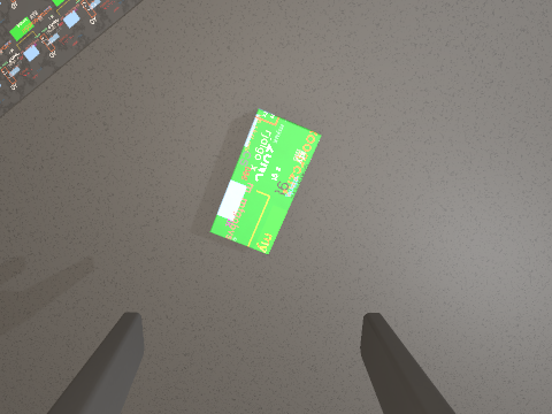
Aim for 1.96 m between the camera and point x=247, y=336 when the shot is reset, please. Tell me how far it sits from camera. approximately 0.492 m
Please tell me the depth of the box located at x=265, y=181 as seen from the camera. approximately 0.384 m
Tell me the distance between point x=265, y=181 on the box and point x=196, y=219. approximately 0.113 m
